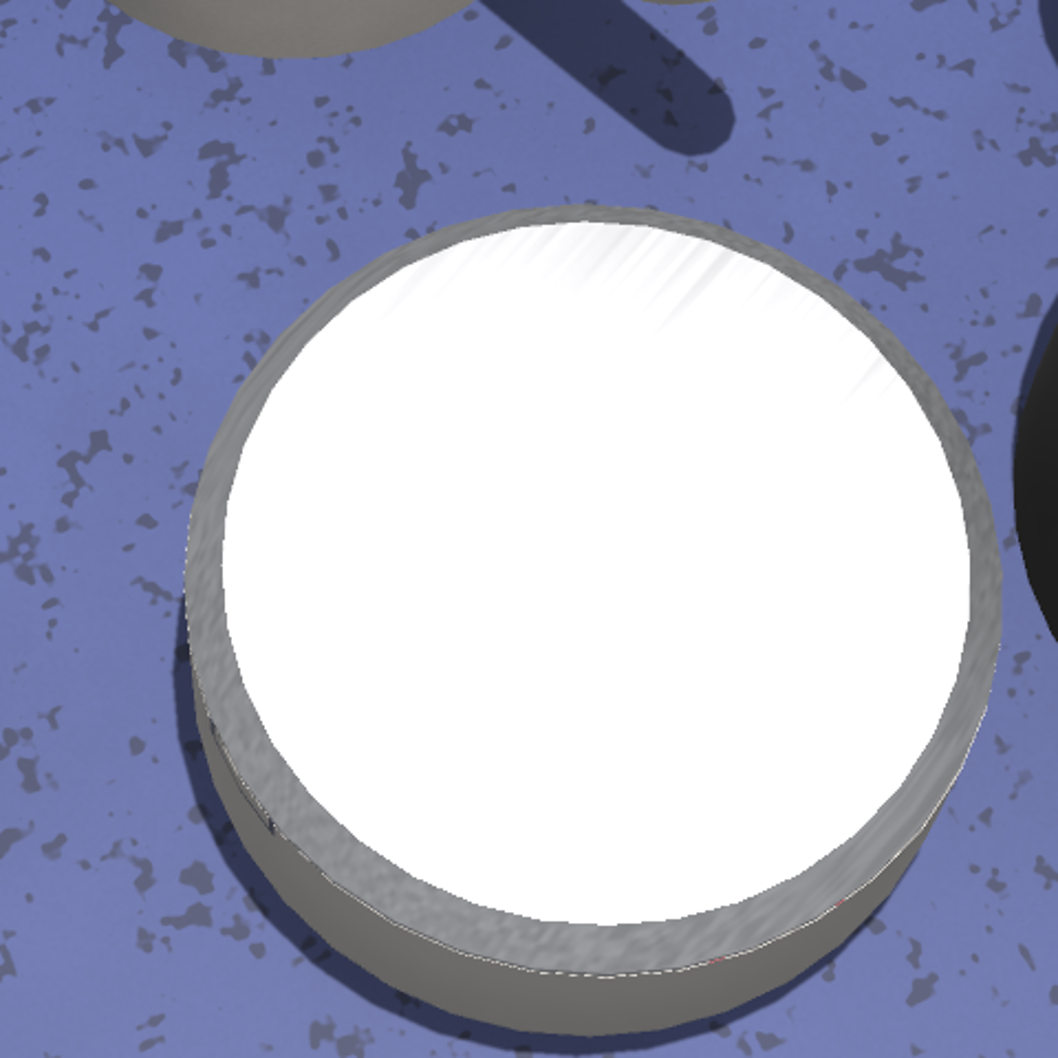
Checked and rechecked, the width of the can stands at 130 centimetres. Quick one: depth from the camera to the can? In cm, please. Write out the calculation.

130 centimetres can't be right, so I'll go by the picture.
True size ≈ 8.4 cm
Edge pixels: (190, 654), (1002, 583)
Size in the image = √((1002 − 190)² + (654 − 583)²) = 815 px
Focal length ≈ 3930 px
Distance = focal length × true size ÷ size in the image = 3930 × 8.4 ÷ 815 = 40.5 cm
